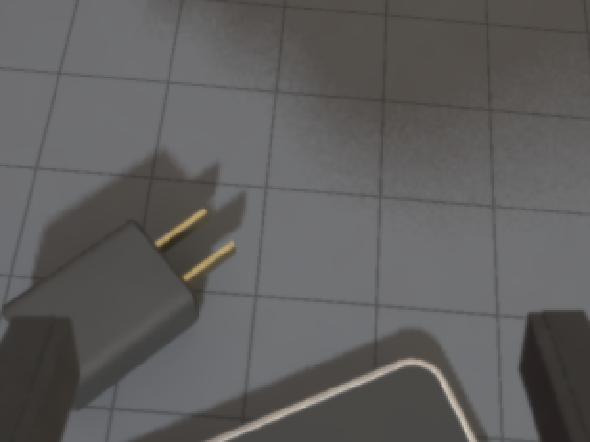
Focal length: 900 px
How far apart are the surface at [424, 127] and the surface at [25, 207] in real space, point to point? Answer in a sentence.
The 3D distance between the surface at [424, 127] and the surface at [25, 207] comes to 12.4 centimetres.
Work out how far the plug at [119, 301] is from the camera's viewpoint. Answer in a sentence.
The range from the camera to the plug at [119, 301] is 23 centimetres.
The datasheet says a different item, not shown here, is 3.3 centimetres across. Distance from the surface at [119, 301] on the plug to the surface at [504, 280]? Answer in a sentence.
The Euclidean distance from the surface at [119, 301] on the plug to the surface at [504, 280] measures 11 centimetres.
